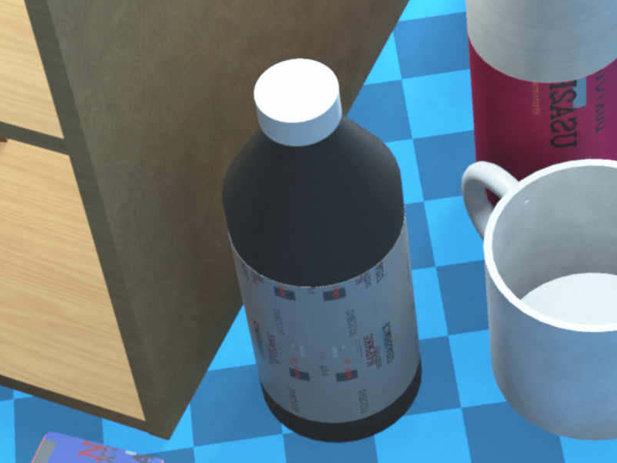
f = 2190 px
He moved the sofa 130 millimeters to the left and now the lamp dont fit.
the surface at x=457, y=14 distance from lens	1039 millimeters
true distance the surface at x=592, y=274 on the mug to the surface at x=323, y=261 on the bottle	173 millimeters
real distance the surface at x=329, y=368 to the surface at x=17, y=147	225 millimeters
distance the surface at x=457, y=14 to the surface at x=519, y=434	239 millimeters
